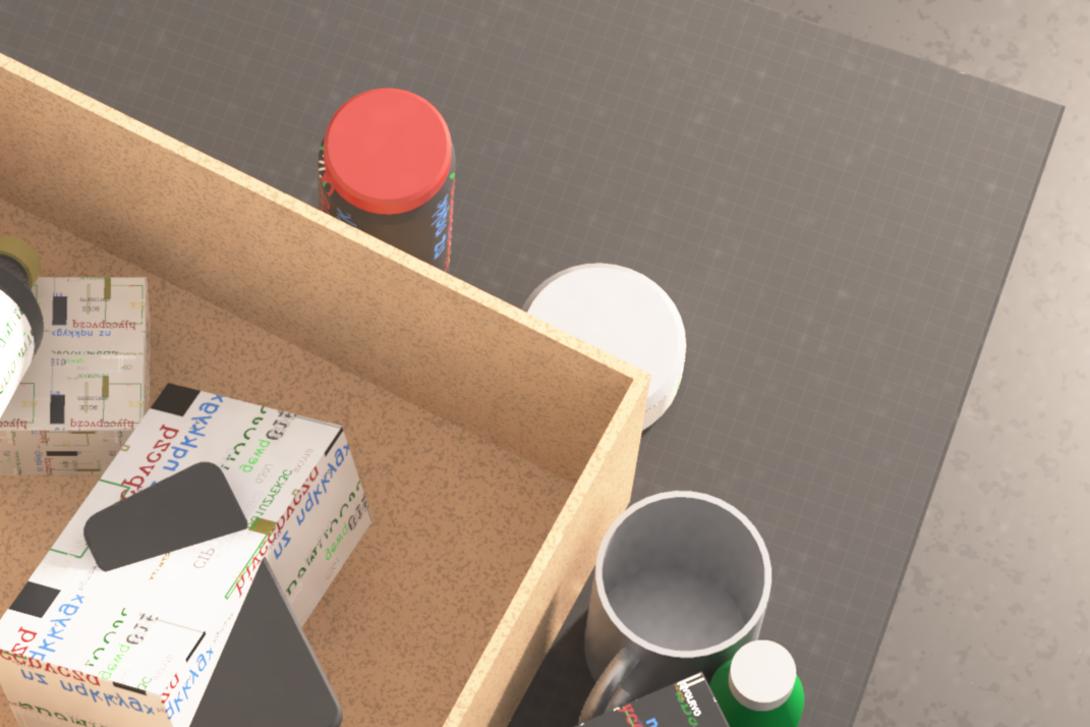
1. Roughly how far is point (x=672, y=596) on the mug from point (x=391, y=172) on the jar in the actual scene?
roughly 0.26 meters
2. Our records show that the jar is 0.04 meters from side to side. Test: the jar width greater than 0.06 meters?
no
